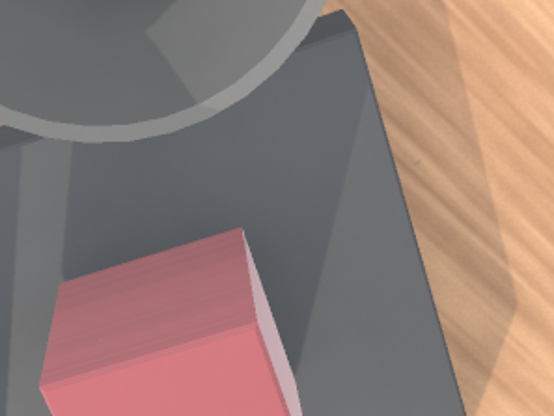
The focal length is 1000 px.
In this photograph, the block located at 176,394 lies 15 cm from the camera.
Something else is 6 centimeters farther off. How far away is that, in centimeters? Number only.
21
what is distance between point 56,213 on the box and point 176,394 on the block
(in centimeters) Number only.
4.3
